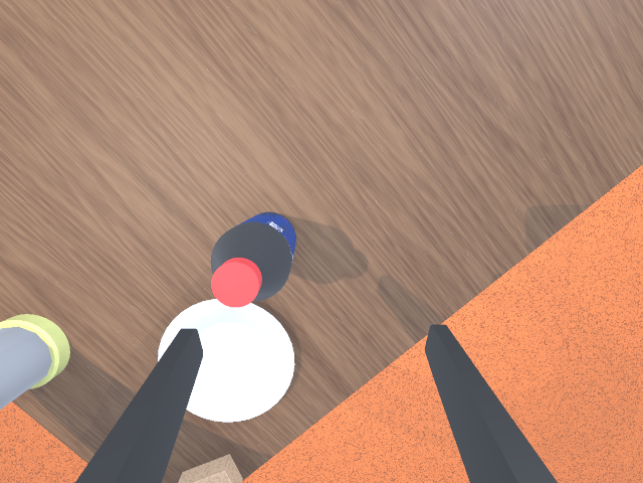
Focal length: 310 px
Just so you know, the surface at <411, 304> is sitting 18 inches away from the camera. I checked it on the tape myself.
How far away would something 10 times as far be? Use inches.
It works out to 180 inches.
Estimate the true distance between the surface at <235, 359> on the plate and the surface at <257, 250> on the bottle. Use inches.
Between the surface at <235, 359> on the plate and the surface at <257, 250> on the bottle, the distance is 11 inches.
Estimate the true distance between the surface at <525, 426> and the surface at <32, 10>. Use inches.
Straight-line distance, the surface at <525, 426> to the surface at <32, 10>: 95 inches.
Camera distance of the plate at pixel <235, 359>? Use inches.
Relative to the camera, the plate at pixel <235, 359> sits at a depth of 18 inches.
